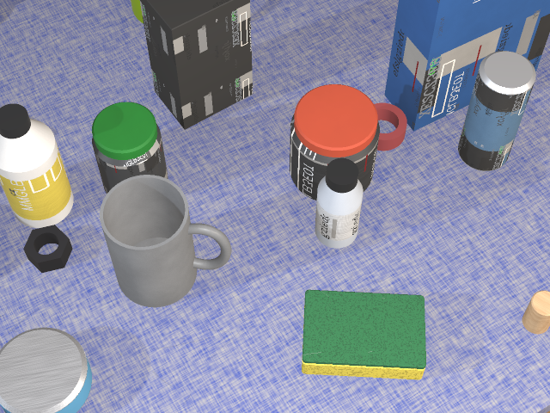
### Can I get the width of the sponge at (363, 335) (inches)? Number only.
3

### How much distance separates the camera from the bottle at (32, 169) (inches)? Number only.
35.1

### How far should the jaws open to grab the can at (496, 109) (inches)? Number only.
2

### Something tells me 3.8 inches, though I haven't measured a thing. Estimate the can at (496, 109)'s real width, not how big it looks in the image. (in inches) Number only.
2

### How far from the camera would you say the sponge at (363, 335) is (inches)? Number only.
34.5

